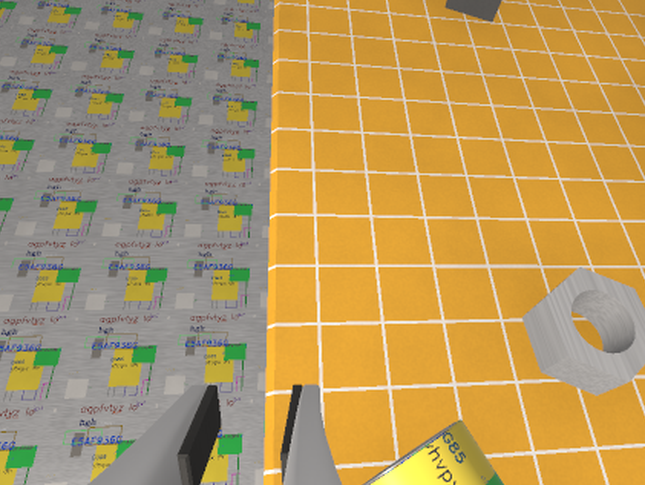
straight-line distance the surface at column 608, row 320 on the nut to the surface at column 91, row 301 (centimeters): 97.5
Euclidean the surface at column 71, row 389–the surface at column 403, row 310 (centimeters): 89.8
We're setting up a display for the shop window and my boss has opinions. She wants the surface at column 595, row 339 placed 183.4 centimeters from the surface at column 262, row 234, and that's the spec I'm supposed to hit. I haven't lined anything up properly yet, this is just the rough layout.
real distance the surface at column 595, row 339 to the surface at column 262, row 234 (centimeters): 95.2
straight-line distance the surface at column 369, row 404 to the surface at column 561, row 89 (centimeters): 14
